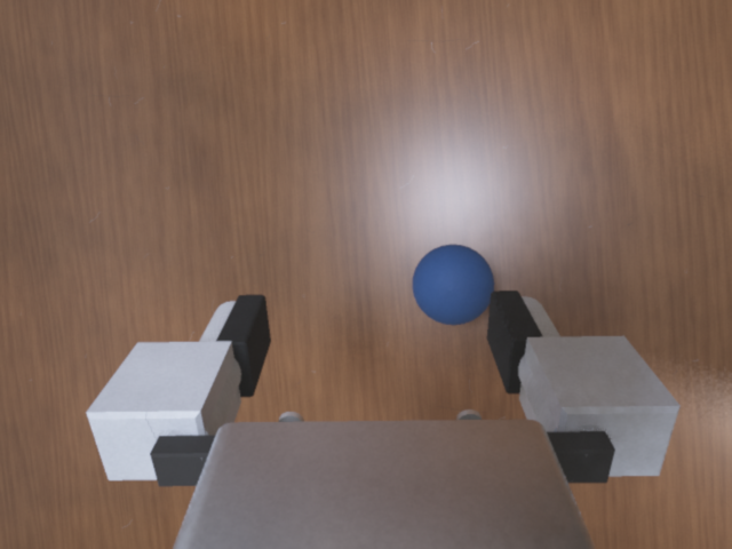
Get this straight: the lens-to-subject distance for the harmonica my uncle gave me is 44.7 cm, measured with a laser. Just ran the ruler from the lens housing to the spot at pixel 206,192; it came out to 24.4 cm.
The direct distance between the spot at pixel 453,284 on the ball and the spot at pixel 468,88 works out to 8.5 cm.
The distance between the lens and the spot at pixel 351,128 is 22.7 cm.
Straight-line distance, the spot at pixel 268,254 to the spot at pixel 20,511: 20.1 cm.
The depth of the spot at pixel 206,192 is 24.4 cm.
